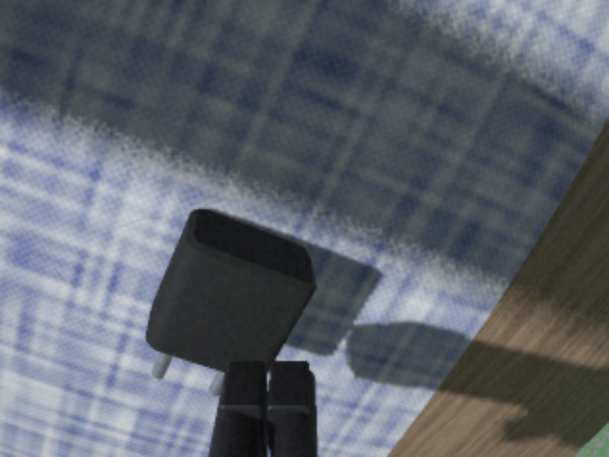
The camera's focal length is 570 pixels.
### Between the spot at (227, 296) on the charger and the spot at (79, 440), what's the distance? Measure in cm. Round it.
approximately 11cm

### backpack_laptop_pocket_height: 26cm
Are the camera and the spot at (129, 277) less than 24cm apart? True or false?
true

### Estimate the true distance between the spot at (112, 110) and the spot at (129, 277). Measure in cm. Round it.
approximately 5cm

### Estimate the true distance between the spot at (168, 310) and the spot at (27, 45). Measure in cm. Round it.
approximately 8cm

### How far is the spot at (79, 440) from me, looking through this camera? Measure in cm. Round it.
approximately 20cm

